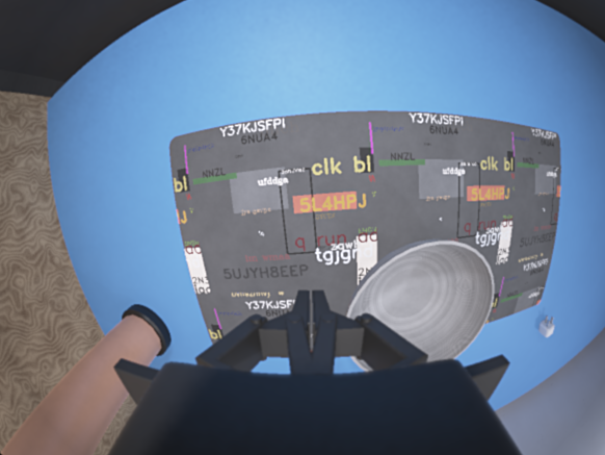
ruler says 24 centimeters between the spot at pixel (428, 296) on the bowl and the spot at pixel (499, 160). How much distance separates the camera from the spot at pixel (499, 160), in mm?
272
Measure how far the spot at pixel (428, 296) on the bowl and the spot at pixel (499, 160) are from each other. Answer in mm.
240
